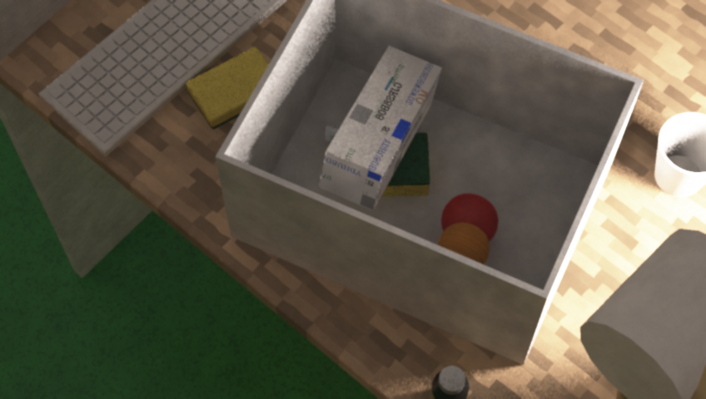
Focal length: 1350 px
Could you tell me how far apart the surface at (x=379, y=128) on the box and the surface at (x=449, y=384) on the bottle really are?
Roughly 32 cm in a straight line.
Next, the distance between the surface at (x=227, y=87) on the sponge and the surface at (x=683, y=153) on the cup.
I'd say 60 cm.
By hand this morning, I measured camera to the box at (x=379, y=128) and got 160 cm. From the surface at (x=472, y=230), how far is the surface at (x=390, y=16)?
Straight line: 29 cm.
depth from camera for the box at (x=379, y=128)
That's given as 160 cm.
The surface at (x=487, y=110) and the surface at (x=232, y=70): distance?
I get 34 cm.
